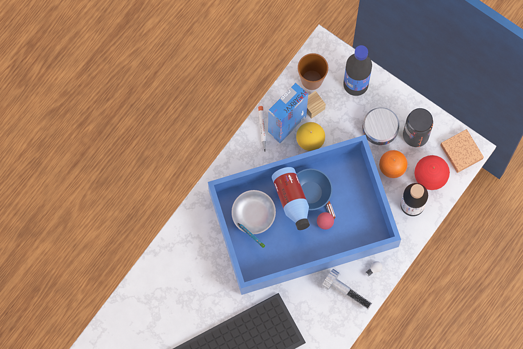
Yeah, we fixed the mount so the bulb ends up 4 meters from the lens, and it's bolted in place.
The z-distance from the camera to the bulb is 4 meters.
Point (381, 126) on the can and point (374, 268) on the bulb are 0.3 meters apart.
